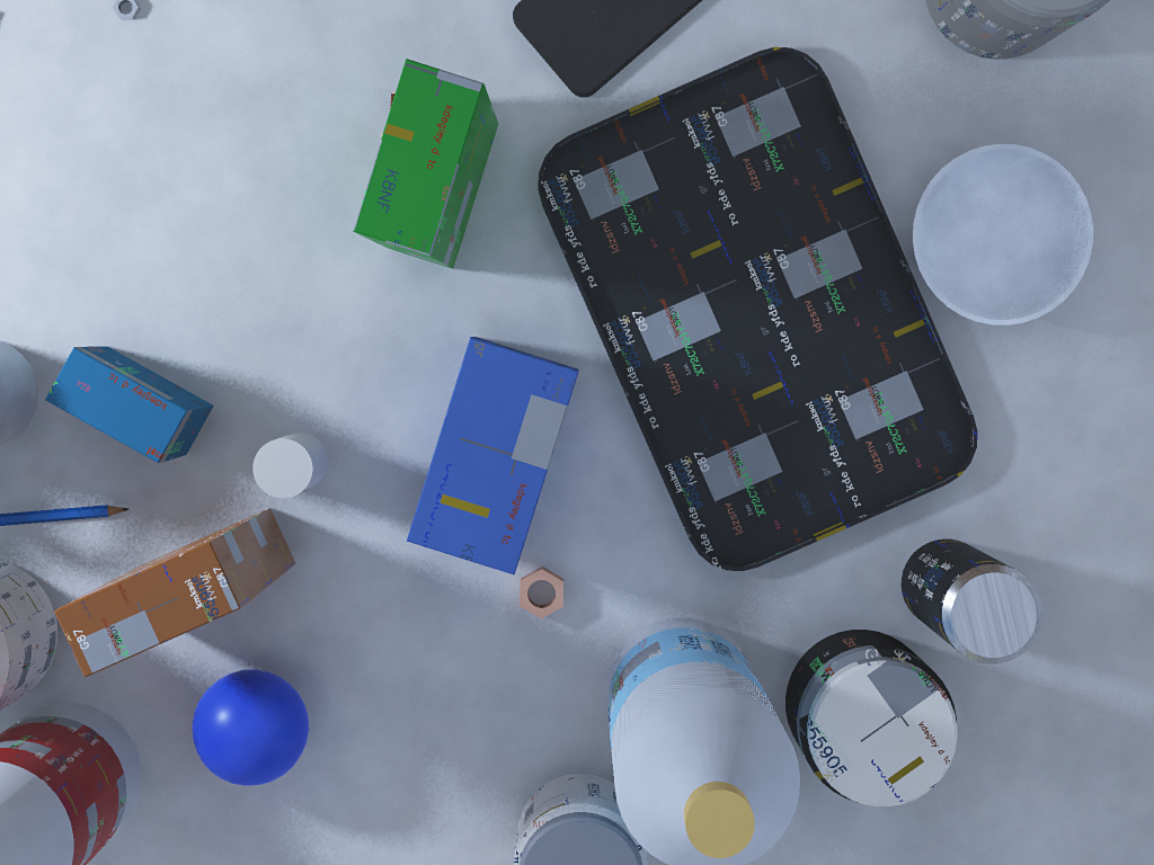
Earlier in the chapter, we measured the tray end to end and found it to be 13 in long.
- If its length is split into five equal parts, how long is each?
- 2.6 in
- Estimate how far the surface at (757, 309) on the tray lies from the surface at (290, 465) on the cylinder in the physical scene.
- 13.5 in
